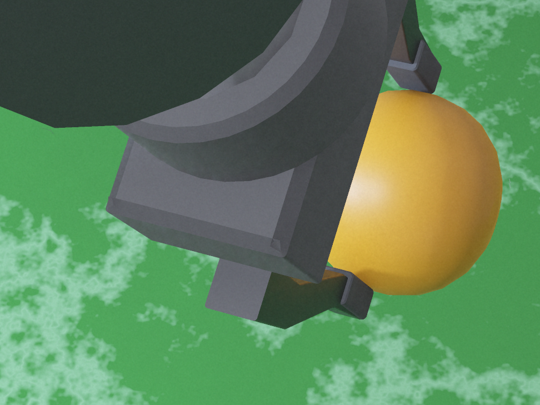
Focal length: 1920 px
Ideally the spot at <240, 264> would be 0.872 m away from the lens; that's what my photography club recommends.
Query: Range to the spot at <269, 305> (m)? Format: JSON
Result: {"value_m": 0.519}
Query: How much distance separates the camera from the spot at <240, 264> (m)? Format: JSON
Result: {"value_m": 0.517}
